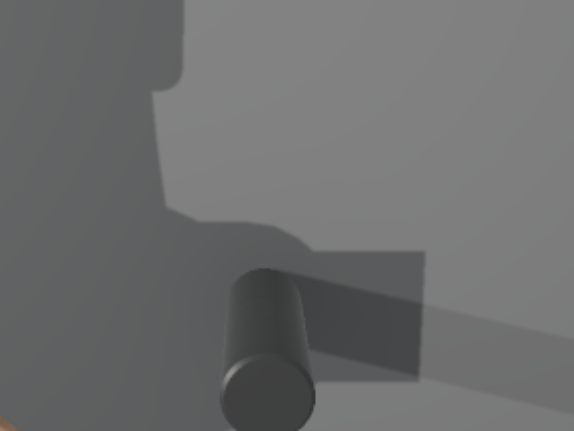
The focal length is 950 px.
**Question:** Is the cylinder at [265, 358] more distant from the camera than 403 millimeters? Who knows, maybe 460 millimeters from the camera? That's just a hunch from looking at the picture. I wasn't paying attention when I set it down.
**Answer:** no

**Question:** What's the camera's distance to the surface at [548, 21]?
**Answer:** 235 millimeters

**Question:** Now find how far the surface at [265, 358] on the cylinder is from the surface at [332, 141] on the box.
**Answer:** 72 millimeters

